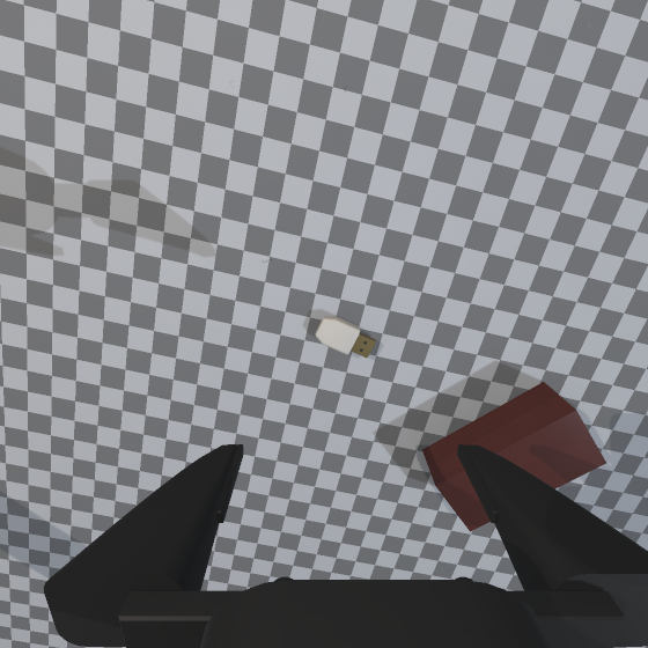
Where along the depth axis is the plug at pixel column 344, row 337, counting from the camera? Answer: 0.231 m
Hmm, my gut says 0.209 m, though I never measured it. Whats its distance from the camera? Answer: 0.231 m
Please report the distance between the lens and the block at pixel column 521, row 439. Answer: 0.224 m
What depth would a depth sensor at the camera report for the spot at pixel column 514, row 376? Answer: 0.249 m
